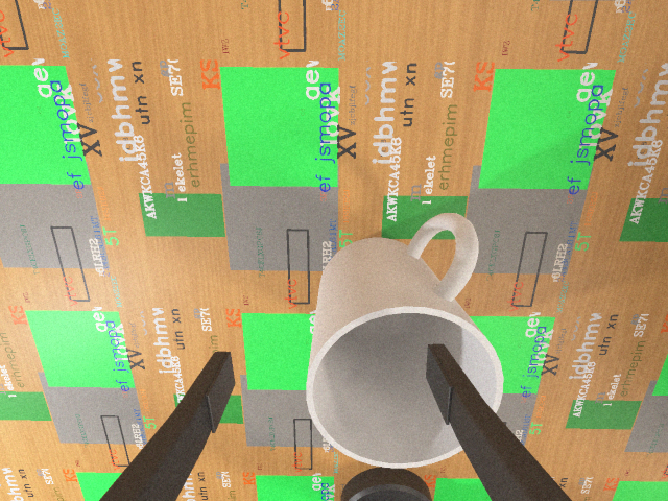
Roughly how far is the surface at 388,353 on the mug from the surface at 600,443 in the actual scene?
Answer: Around 23.5 cm
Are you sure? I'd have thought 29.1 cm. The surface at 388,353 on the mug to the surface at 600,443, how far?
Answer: Around 23.5 cm
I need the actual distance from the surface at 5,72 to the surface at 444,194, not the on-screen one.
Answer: Around 30.3 cm
